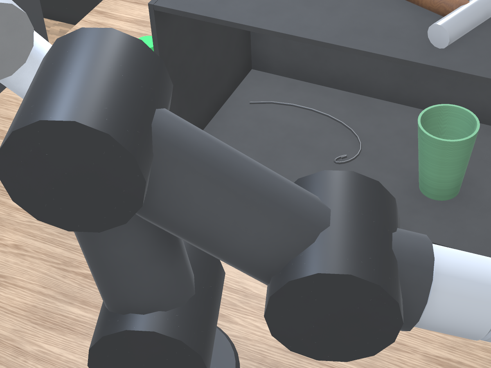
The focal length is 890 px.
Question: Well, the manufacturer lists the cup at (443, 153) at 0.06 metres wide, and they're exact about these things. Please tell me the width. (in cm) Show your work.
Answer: True size ≈ 6.0 cm, as given
There's nothing to calculate: the width is 6.0 cm.
